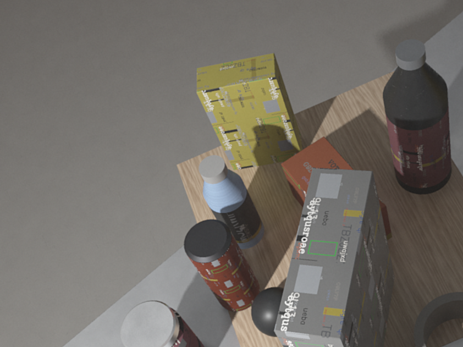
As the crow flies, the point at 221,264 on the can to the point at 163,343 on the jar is 10 cm.
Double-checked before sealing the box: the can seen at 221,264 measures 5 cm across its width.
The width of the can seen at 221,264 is 5 cm.
